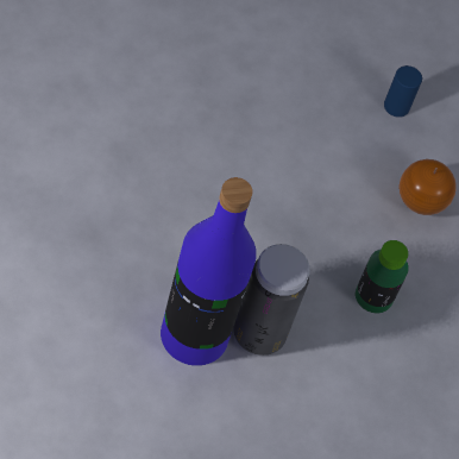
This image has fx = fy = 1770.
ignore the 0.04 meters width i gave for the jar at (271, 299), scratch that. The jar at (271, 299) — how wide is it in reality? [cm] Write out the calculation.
Depth ~ 186.4 cm
Edge pixels: (246, 291), (297, 308)
Apparent size = sqrt((297 - 246)**2 + (308 - 291)**2) = 54 px
Physical size = depth * apparent size / focal length = 186.4 * 54 / 1770 = 5.7 cm
